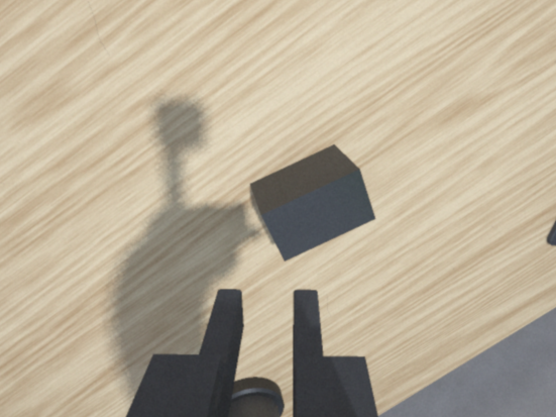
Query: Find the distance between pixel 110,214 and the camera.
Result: 36.3 centimetres
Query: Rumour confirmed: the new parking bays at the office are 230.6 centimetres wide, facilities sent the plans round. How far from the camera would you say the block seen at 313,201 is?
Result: 32.6 centimetres
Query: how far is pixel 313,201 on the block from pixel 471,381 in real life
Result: 53.7 centimetres
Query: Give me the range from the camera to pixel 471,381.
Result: 66.3 centimetres
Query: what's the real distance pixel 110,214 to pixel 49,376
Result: 21.1 centimetres
